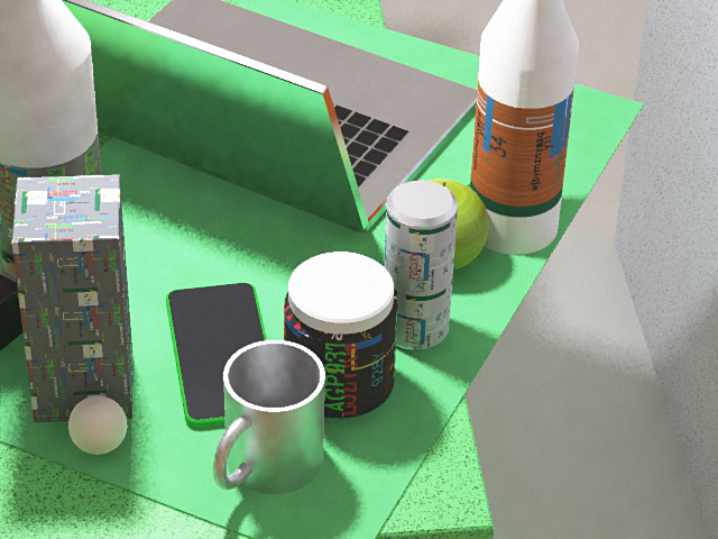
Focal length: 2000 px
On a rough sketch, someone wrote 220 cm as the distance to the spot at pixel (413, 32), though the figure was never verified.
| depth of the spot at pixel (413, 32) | 294 cm. |
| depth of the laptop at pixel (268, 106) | 155 cm. |
